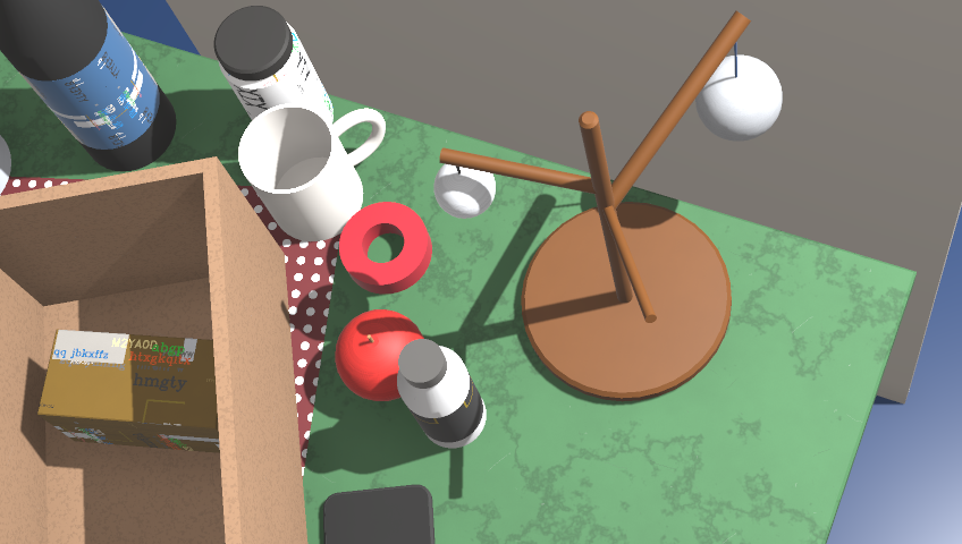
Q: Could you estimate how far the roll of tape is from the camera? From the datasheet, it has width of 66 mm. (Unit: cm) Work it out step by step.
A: Physical size = 6.6 cm (given)
Edge pixels: (346, 267), (425, 227)
Apparent size = sqrt((425 - 346)^2 + (267 - 227)^2) = 89 px
Focal length ≈ 1640 px
Depth = focal length * physical size / apparent size = 1640 * 6.6 / 89 = 121.6 cm
